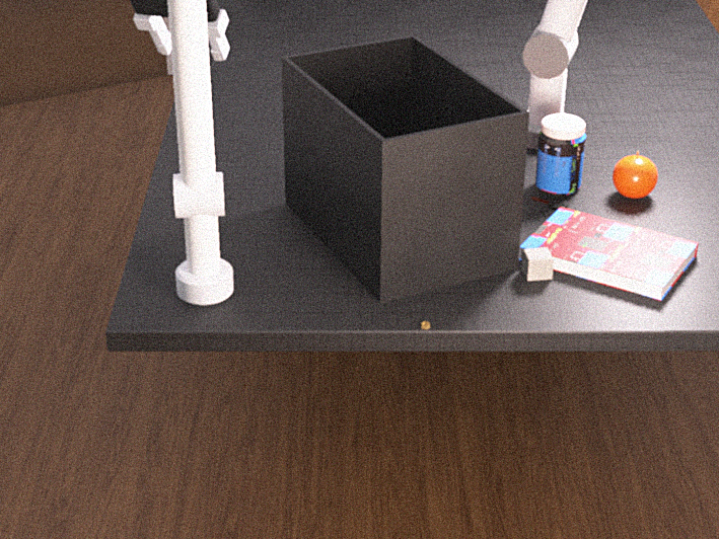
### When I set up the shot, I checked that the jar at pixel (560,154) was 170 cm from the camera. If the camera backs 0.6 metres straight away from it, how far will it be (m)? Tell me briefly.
Going by the figure you gave, it's 2.3 metres.

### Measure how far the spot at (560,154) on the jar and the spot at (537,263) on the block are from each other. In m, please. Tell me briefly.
I get 0.23 metres.

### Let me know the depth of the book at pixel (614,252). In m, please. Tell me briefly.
That's 1.56 metres.

